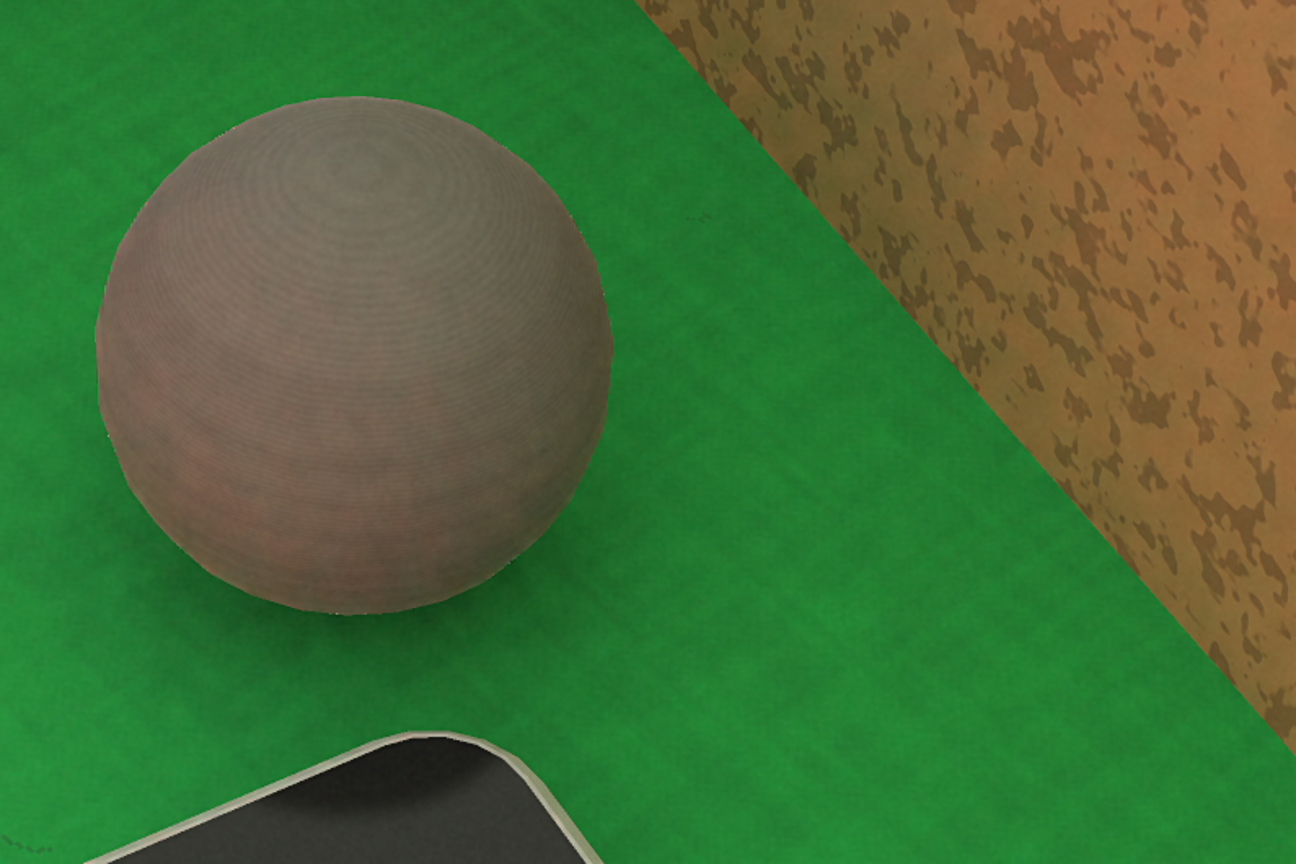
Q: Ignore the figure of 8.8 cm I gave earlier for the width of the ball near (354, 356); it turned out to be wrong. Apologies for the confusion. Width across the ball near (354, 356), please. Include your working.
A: Distance ~ 32.8 cm
Endpoints: (96, 355), (612, 355)
Apparent span = 612 - 96 = 516 px
Focal length ~ 4060 px
Real span = distance * apparent span / focal length = 32.8 * 516 / 4060 = 4.2 cm
